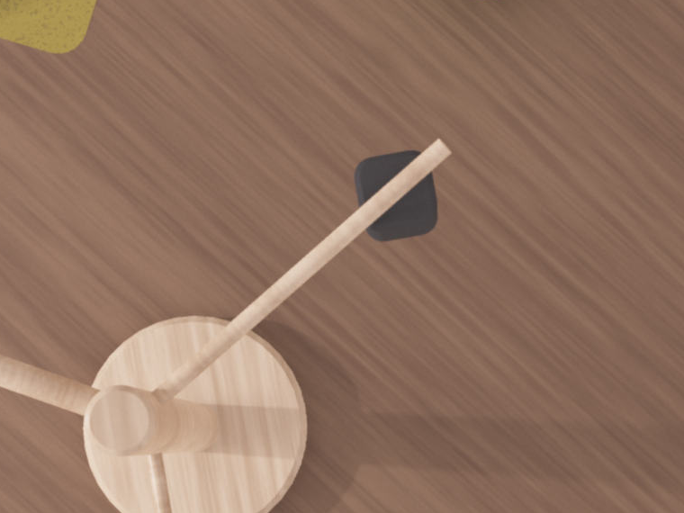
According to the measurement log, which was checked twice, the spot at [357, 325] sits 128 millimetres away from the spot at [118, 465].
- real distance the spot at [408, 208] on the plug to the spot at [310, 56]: 303 millimetres
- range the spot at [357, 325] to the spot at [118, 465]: 128 millimetres
